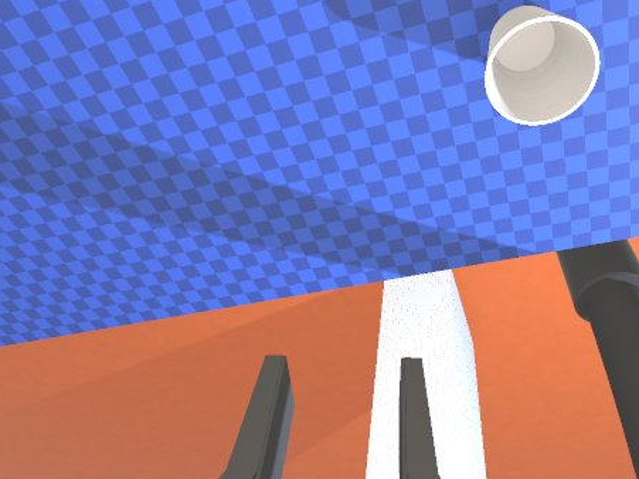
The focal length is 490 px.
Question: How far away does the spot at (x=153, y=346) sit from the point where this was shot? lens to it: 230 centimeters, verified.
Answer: 230 centimeters.

